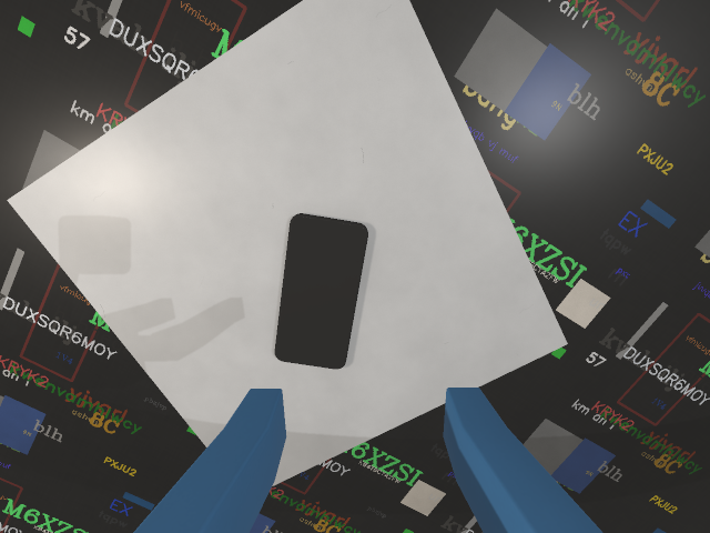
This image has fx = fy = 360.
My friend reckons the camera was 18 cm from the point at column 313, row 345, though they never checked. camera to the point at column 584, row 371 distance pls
Its depth is about 35 cm.
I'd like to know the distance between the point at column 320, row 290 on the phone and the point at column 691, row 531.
They're about 50 cm apart.
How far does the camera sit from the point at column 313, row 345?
It's roughly 33 cm from the lens.
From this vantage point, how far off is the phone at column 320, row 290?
The phone at column 320, row 290 sits about 32 cm away.
